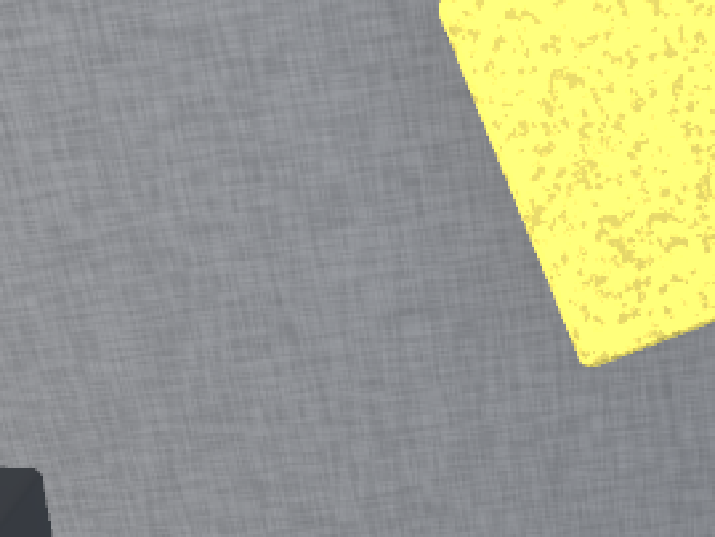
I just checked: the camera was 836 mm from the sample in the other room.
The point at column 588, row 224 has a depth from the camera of 280 mm.
